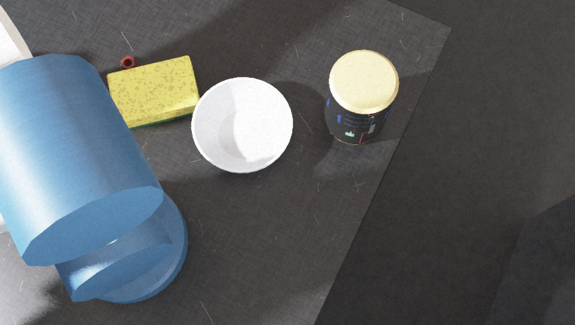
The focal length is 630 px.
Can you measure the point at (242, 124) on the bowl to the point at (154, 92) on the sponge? around 11.1 cm
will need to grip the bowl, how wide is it around 11.5 cm
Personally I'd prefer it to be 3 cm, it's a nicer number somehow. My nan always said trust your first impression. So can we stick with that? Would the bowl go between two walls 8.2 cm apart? no
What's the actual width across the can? around 6.9 cm
